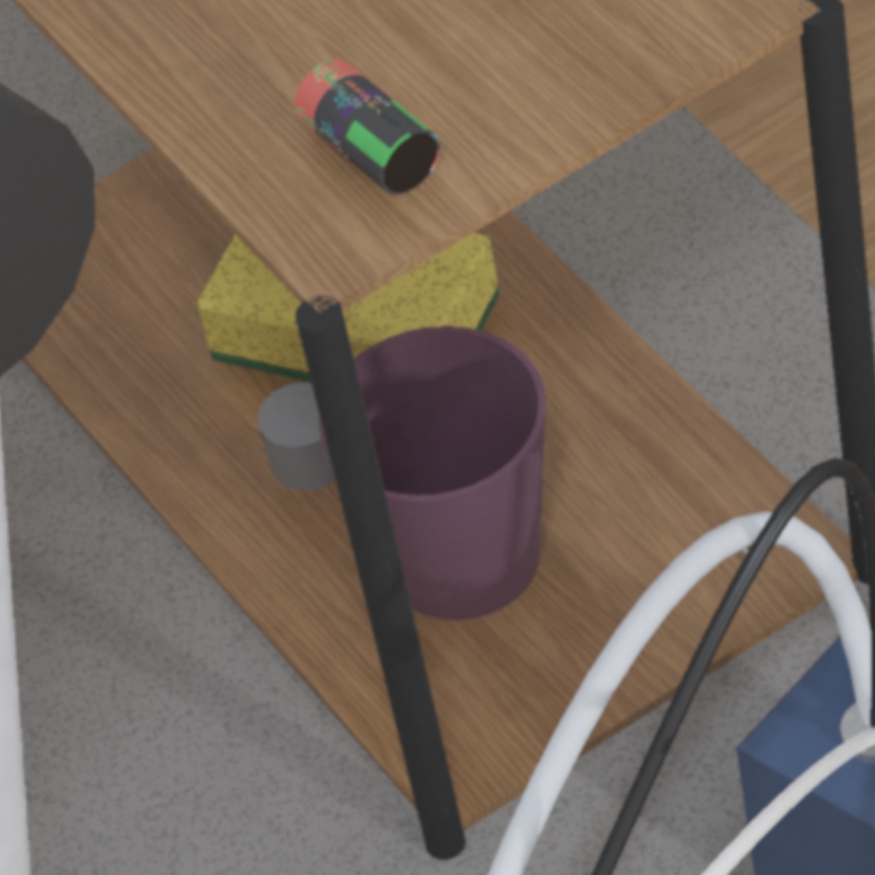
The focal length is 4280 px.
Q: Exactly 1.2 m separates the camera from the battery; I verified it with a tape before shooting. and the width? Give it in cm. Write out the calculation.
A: Distance ≈ 120.0 cm (your figure)
Edge pixels: (344, 154), (389, 98)
Span in the image = √((389 − 344)² + (154 − 98)²) = 72 px
True span = distance × span in the image / focal length = 120.0 × 72 / 4280 = 2.0 cm
